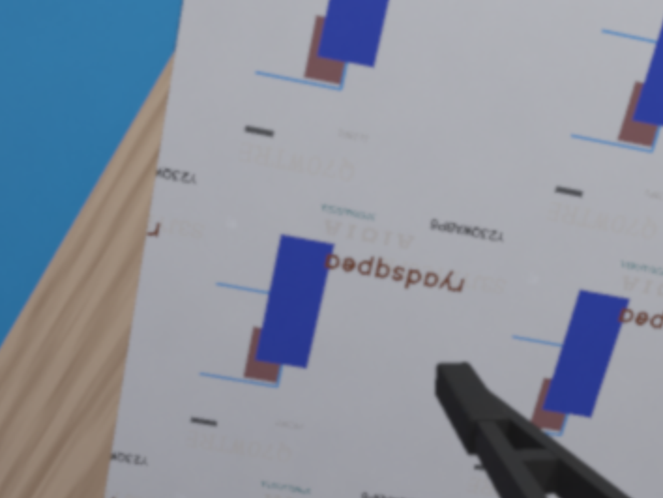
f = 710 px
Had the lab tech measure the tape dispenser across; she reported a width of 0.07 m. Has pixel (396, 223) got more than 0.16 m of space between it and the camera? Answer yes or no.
Yes.
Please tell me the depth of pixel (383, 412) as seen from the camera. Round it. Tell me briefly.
That's 0.23 m.
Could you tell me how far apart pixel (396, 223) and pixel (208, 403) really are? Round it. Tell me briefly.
About 0.08 m apart.
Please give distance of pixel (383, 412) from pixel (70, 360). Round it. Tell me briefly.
About 0.1 m apart.
